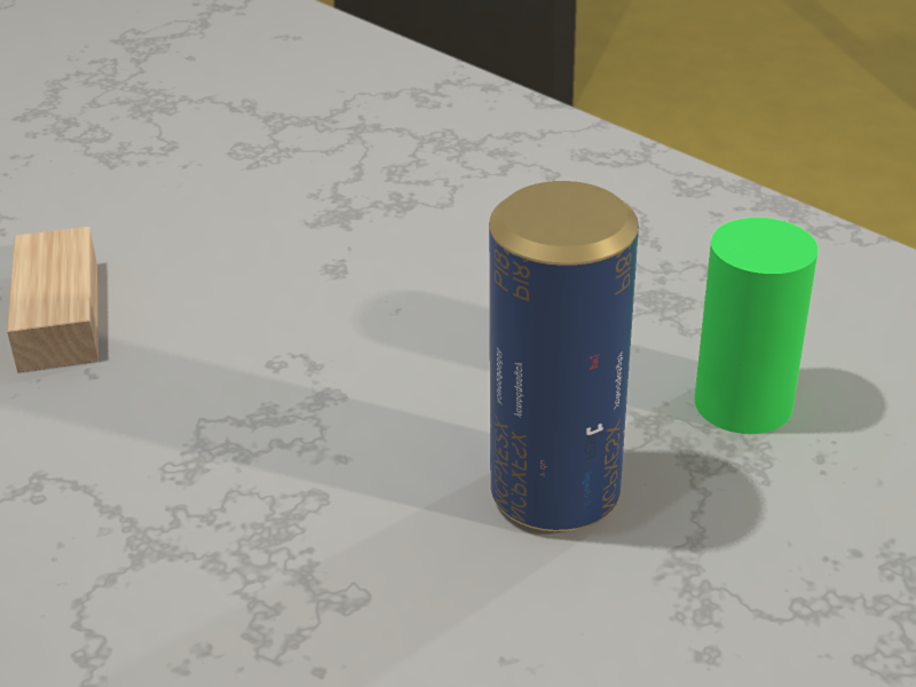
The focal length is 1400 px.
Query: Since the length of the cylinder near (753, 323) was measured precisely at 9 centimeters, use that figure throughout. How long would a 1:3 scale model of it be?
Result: 3 centimeters
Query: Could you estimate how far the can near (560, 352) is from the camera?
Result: 49 centimeters
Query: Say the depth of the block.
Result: 63 centimeters
